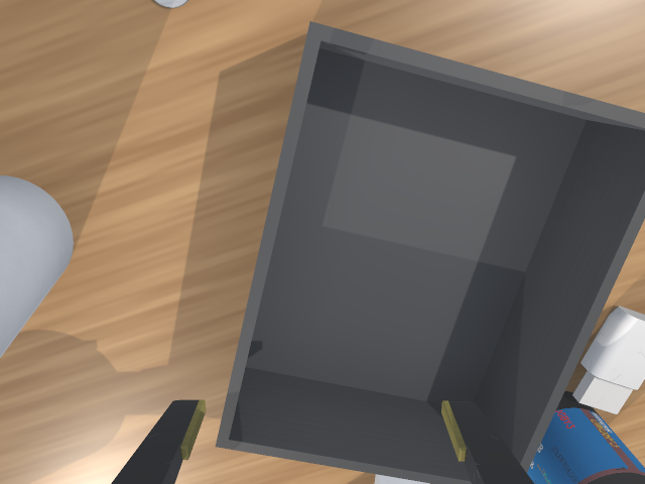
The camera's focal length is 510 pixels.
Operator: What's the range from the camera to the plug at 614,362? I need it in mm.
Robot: 254 millimetres
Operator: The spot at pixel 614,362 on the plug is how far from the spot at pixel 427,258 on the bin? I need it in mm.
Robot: 108 millimetres
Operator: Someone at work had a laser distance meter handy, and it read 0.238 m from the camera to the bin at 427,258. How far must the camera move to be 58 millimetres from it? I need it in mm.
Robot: 180 millimetres
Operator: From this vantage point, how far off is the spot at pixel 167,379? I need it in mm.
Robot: 256 millimetres
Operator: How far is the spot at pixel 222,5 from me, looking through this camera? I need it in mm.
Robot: 202 millimetres
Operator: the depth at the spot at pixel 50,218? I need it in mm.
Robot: 212 millimetres
